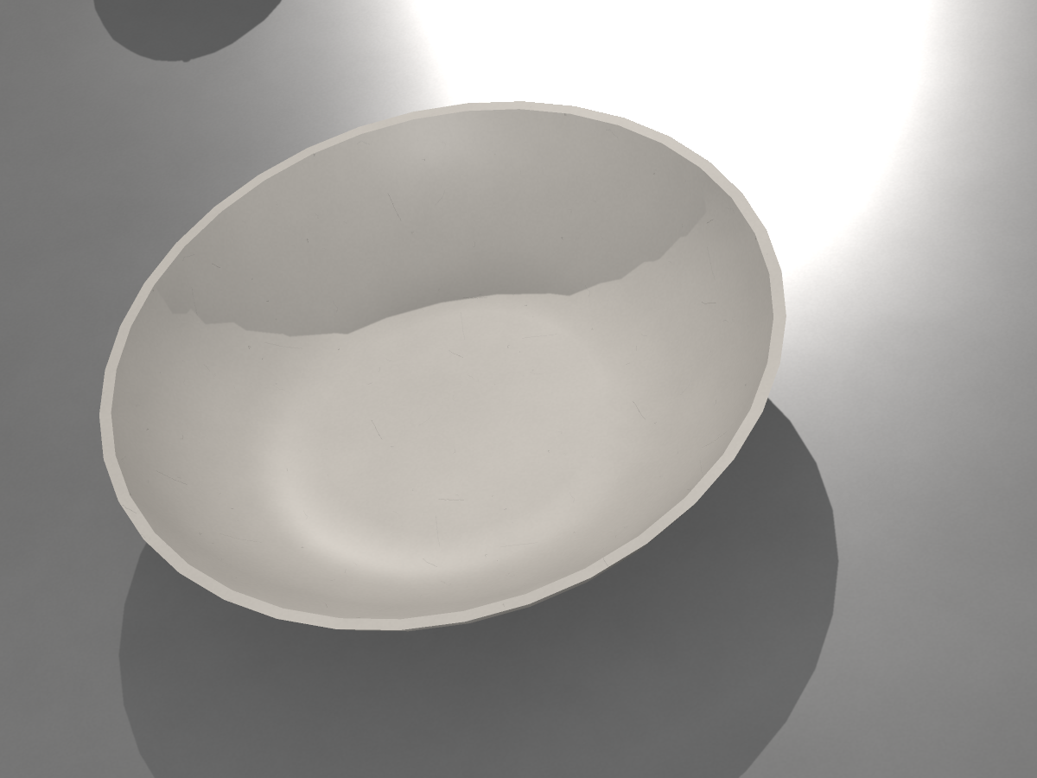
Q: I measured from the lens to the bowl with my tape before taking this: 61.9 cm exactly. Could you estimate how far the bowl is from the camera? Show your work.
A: Depth = 61.9 cm (given)
So the depth is 61.9 cm.
